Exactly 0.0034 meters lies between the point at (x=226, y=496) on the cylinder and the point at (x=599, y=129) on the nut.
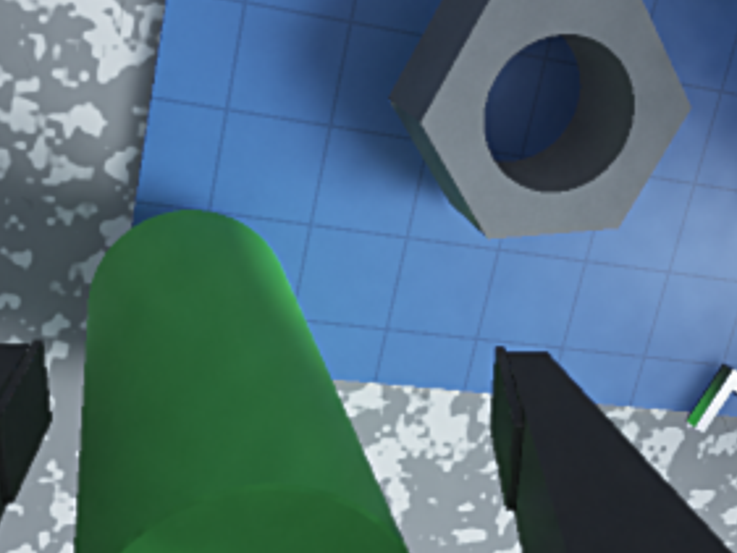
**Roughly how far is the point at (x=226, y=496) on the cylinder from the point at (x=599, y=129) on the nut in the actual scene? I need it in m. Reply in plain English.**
I think there's been a mix-up: it looks like 0.104 meters, not 0.0034 meters.

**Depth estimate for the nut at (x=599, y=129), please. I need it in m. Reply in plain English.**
It's about 0.173 meters away.

